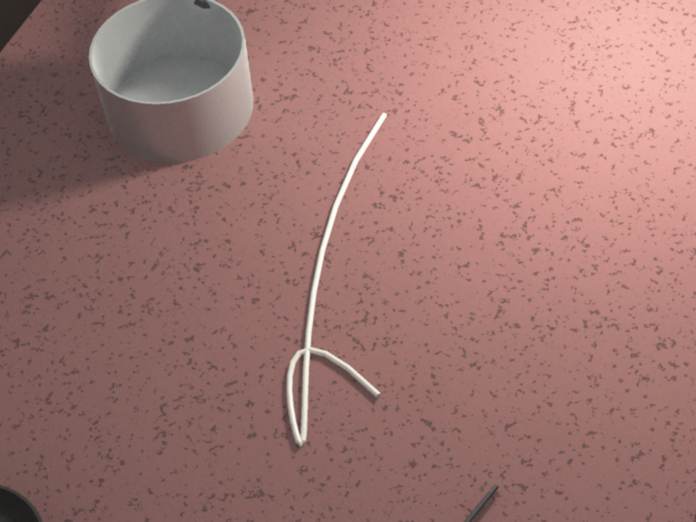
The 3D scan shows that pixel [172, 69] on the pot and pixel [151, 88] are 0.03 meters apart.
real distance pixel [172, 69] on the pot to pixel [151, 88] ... 0.03 meters
